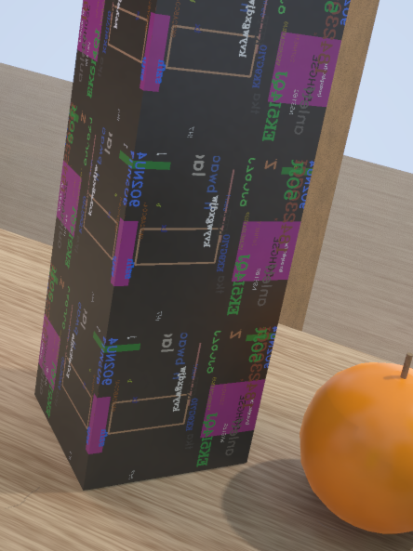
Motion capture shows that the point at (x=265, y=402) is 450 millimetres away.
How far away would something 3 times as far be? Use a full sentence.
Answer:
It works out to 1350 millimetres.
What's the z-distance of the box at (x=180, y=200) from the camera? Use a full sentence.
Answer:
The distance from the camera to the box at (x=180, y=200) is 317 millimetres.
